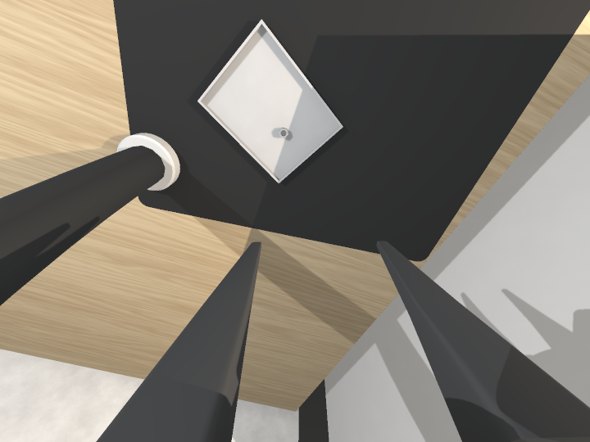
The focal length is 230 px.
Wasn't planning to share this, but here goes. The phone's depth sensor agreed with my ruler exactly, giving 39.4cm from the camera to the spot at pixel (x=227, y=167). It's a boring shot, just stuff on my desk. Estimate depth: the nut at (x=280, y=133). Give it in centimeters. 35.5
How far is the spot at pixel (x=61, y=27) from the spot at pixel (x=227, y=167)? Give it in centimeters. 26.7
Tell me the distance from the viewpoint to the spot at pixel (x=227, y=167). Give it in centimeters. 39.4
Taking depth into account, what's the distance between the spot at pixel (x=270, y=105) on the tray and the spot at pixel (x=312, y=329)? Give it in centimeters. 52.6
